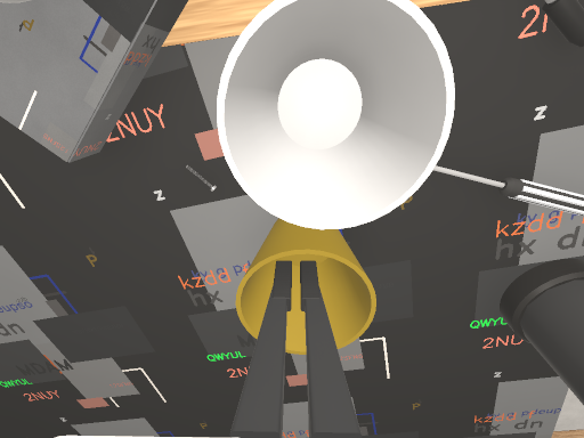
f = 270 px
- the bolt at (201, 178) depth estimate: 21.5 centimetres
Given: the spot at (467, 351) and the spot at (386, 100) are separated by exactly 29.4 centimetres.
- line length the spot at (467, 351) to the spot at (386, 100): 29.4 centimetres
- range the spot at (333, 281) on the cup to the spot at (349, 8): 17.7 centimetres
